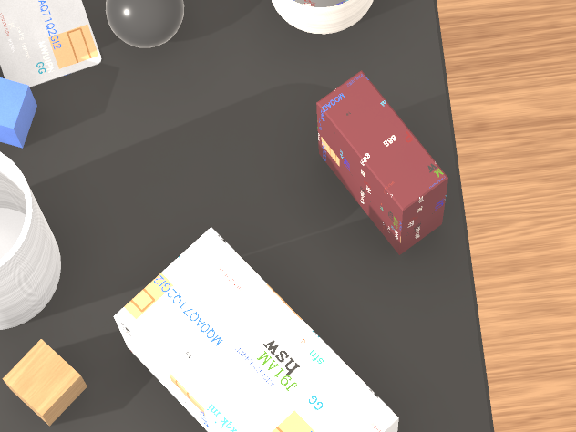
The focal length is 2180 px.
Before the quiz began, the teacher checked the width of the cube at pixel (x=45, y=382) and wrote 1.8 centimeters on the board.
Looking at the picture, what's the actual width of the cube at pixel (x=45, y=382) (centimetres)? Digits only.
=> 1.8
